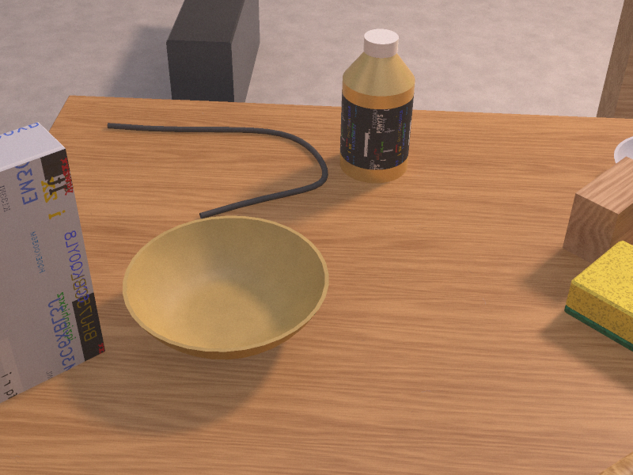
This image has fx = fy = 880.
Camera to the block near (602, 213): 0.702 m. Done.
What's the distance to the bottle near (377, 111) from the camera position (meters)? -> Around 0.772 m.
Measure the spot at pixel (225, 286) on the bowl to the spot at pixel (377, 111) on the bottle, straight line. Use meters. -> Around 0.208 m.
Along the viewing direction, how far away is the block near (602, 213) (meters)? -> 0.702 m.
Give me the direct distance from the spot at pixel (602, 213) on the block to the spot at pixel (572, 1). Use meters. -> Around 2.41 m.
